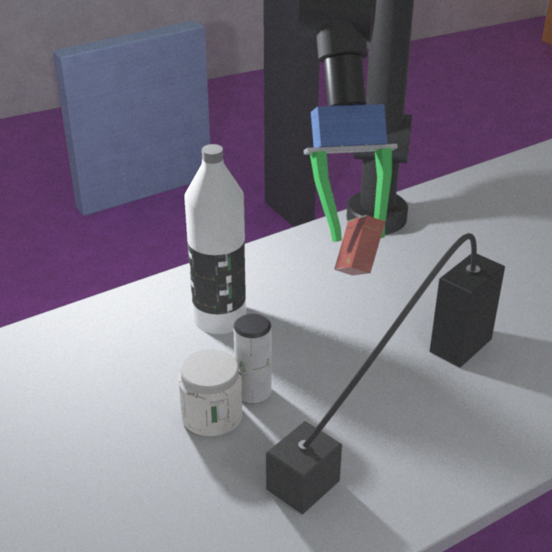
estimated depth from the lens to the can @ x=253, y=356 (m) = 1.29
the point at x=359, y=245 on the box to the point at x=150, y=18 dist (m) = 2.71
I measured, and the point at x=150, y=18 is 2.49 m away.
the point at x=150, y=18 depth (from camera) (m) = 2.49
